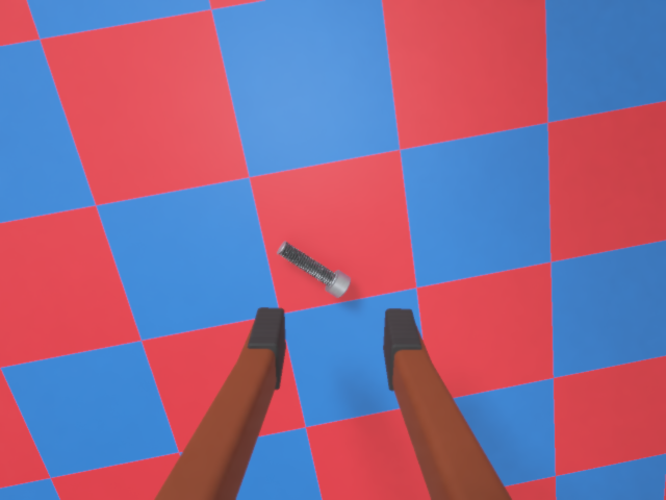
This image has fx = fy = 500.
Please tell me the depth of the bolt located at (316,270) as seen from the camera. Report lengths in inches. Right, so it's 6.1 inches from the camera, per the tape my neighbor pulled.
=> 6.1
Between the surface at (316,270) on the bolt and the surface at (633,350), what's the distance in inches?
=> 4.8
